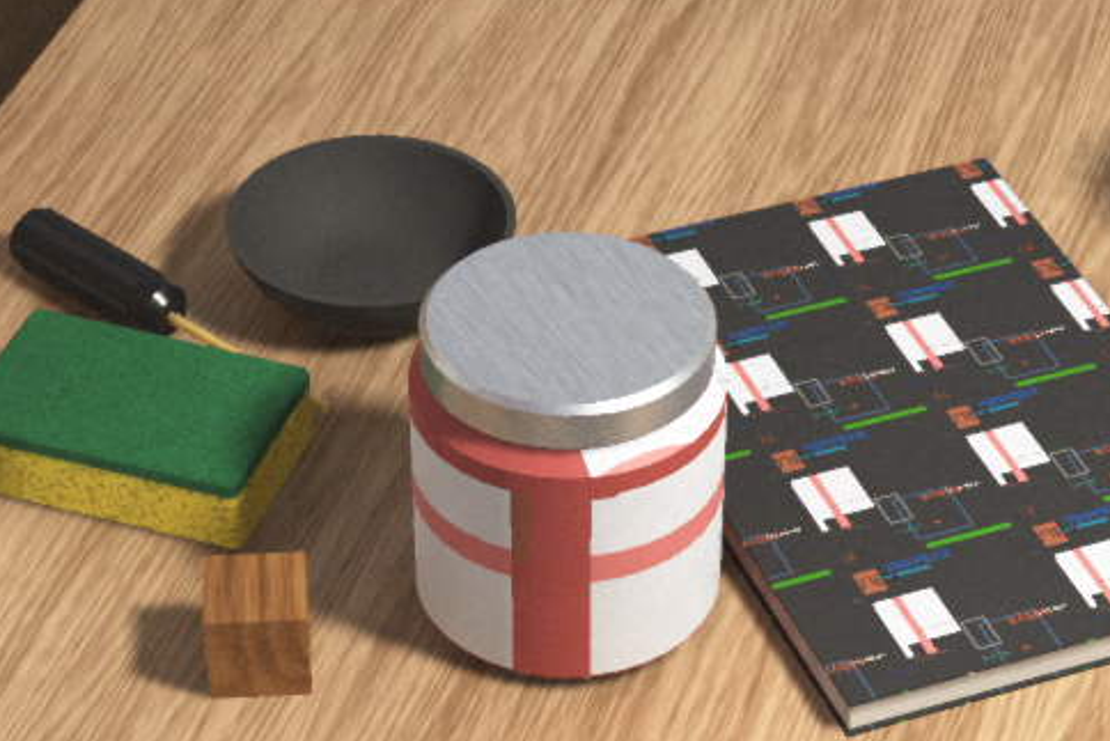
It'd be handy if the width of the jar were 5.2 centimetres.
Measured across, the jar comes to 8.3 centimetres.
